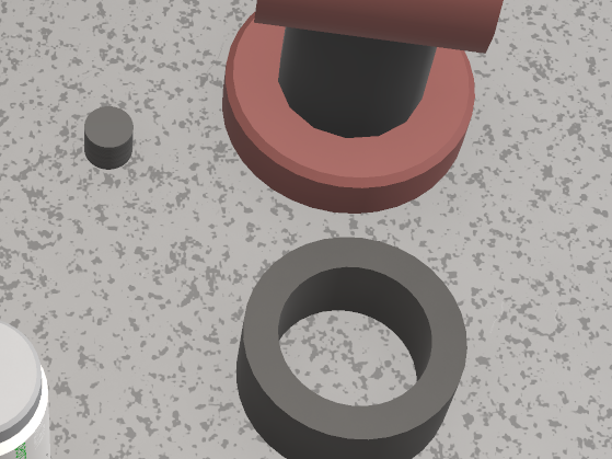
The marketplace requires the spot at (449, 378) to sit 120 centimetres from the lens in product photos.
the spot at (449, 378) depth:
89.4 centimetres
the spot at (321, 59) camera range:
92.3 centimetres
